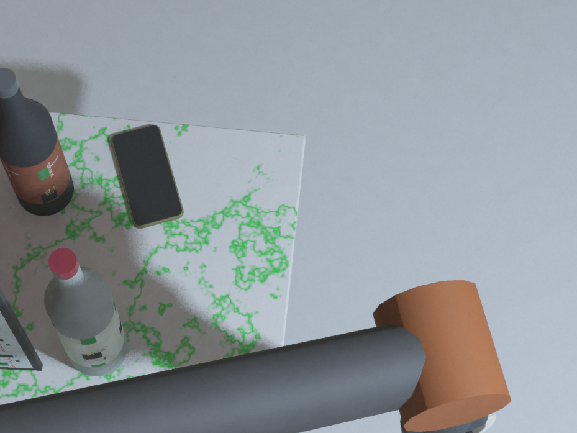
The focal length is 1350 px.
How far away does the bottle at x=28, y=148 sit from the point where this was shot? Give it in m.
1.6 m
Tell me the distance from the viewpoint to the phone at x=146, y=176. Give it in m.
1.79 m
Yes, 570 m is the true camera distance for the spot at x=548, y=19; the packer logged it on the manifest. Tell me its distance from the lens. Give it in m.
Roughly 2.64 m. The 570 m figure must have the wrong number or unit.
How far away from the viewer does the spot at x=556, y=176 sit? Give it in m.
2.51 m
